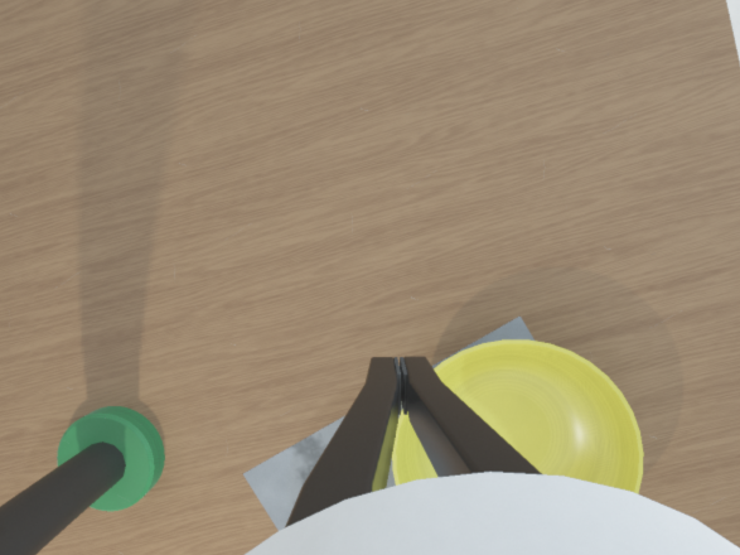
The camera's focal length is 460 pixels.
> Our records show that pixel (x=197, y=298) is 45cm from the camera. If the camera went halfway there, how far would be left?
22.5cm.
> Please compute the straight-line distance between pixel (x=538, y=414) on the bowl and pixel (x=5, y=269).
53.2cm.
